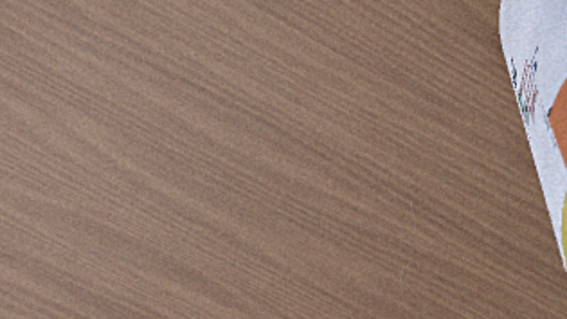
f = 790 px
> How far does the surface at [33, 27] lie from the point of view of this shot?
Maybe 10 inches.
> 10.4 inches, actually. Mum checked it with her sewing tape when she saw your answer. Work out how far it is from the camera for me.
10.4 inches from the camera.
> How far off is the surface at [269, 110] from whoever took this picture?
10.4 inches.
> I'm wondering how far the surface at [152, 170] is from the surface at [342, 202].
It comes to 2.6 inches.
